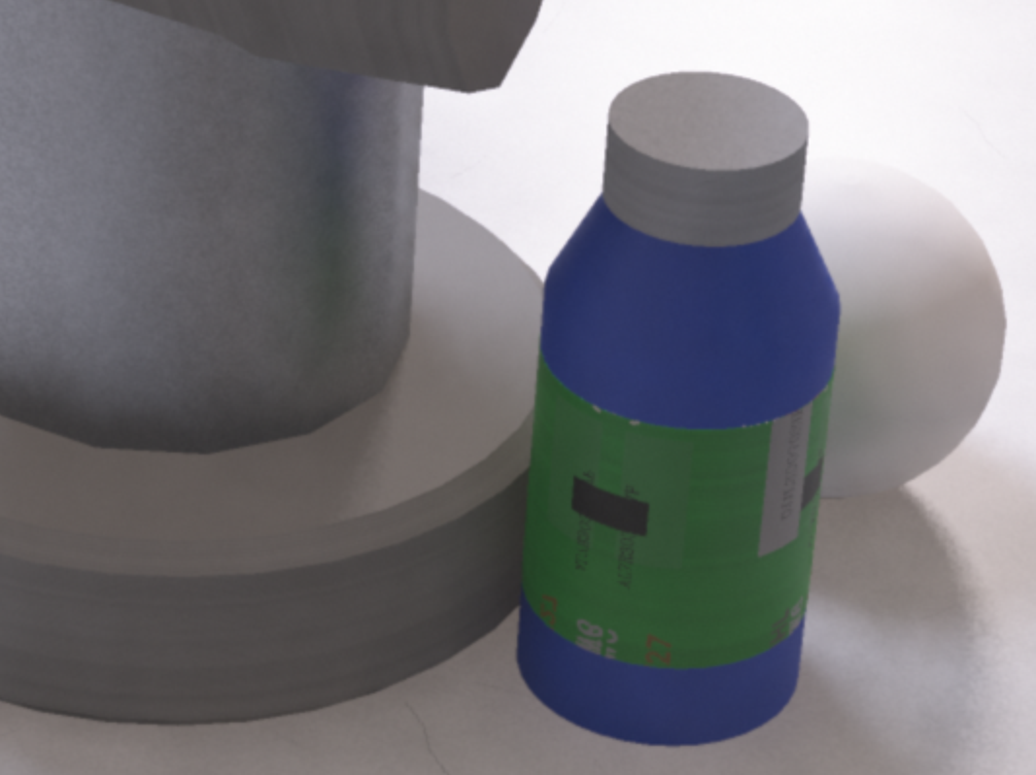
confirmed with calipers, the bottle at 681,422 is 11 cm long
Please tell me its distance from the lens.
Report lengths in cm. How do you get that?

Physical size = 11.0 cm (your figure)
Edge pixels: (646, 744), (715, 72)
Size in pixels = √((715 − 646)² + (744 − 72)²) = 676 px
Focal length ≈ 4820 px
Depth = focal length × physical size / size in pixels = 4820 × 11.0 / 676 = 78.4 cm
